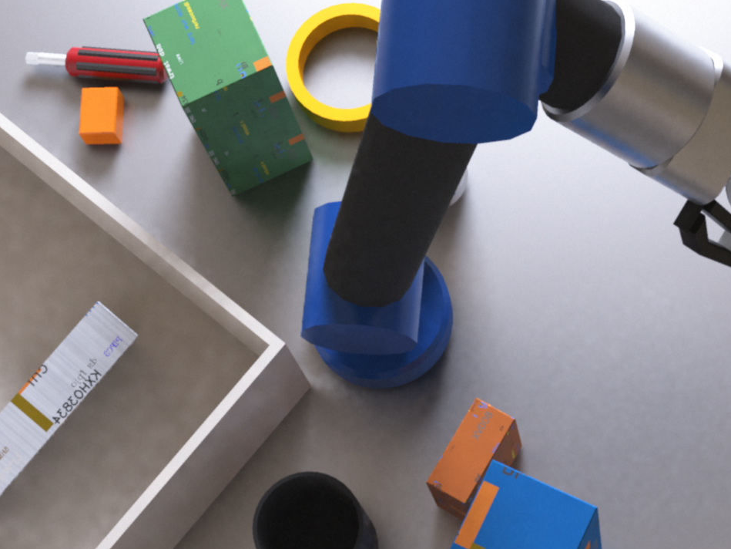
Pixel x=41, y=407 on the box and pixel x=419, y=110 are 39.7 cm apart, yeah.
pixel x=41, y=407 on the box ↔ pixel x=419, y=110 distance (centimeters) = 39.7
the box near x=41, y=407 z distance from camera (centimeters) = 106.8
